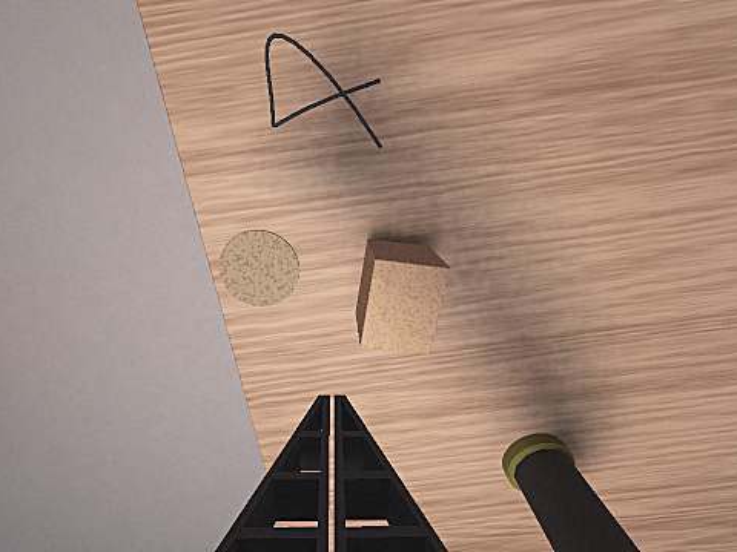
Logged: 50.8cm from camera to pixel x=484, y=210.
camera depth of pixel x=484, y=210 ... 50.8cm
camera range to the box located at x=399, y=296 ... 42.8cm
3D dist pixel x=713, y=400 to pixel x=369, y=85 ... 77.2cm
